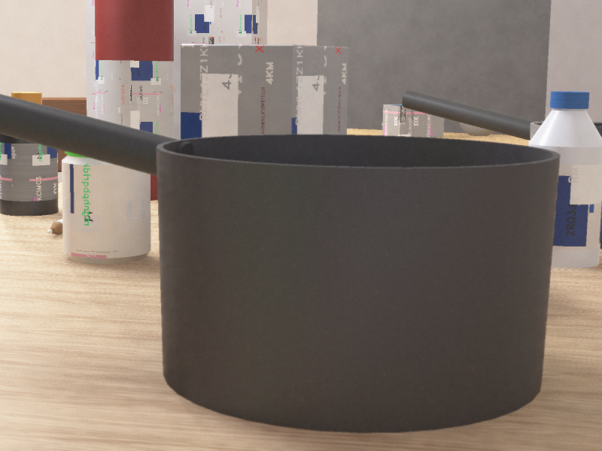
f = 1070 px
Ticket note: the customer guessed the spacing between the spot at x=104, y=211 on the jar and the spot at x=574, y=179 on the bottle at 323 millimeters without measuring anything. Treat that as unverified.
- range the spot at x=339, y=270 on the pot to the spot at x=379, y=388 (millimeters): 55
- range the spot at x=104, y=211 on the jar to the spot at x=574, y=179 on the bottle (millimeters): 363
